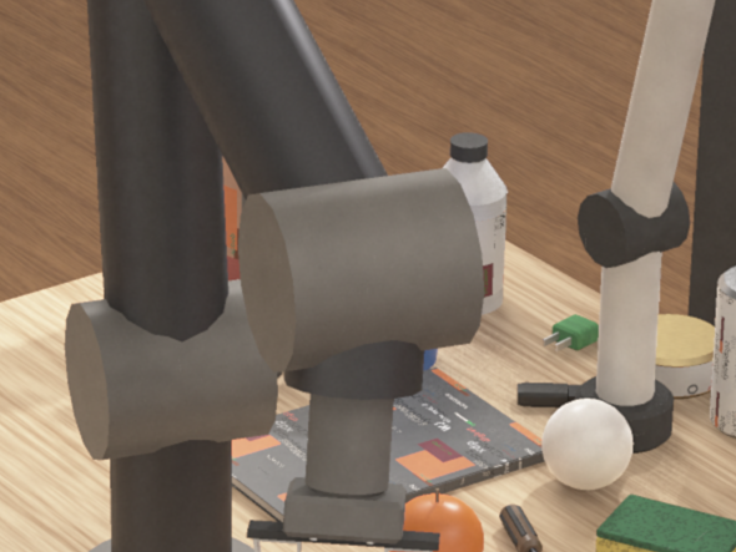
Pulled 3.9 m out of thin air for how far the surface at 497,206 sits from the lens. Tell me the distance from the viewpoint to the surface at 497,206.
3.04 m
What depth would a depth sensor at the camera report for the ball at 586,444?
2.77 m
